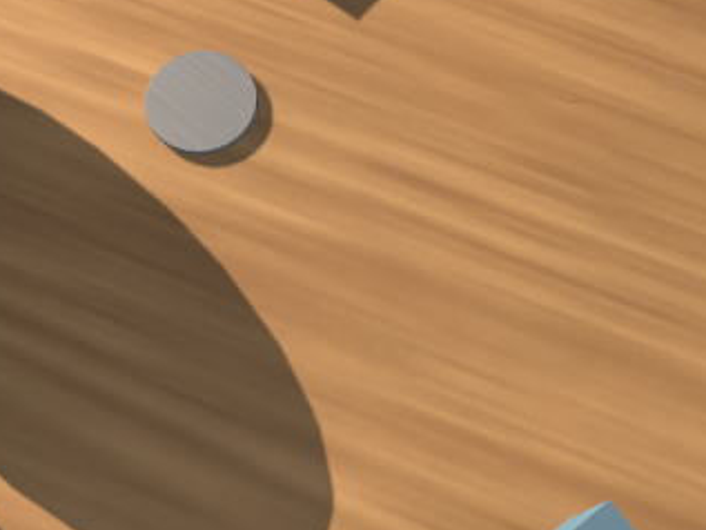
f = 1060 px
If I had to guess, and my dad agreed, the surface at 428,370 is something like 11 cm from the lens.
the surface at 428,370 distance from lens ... 20.8 cm.
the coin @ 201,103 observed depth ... 22.5 cm.
